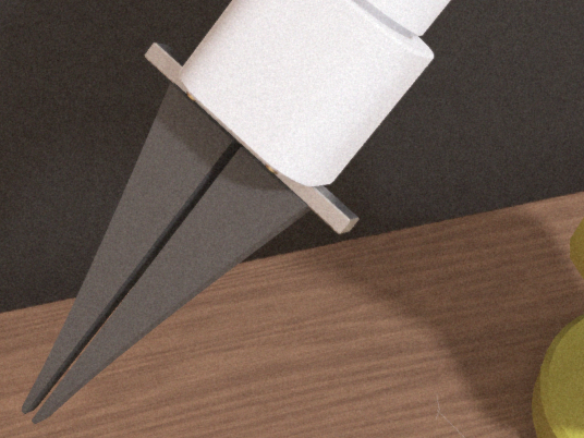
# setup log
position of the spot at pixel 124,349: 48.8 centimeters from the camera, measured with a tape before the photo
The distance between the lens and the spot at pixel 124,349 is 48.8 centimeters.
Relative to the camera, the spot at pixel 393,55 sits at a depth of 41.9 centimeters.
